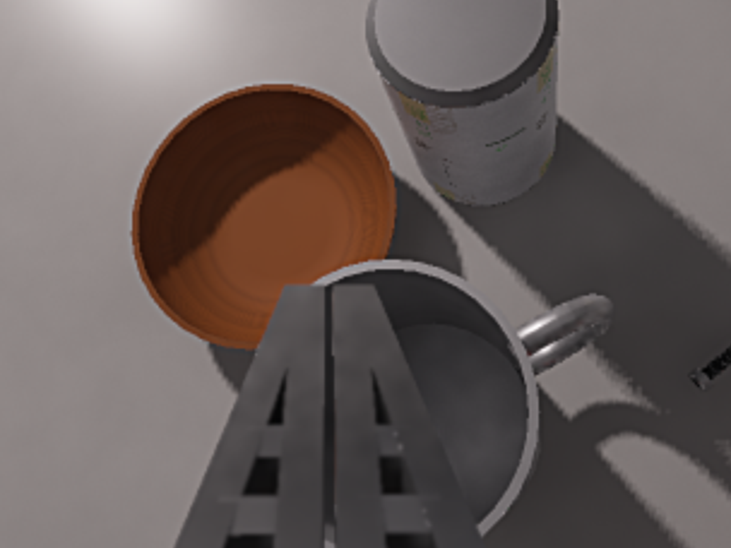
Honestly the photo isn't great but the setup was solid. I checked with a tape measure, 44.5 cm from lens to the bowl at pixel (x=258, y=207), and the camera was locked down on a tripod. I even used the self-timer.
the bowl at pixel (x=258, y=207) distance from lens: 44.5 cm
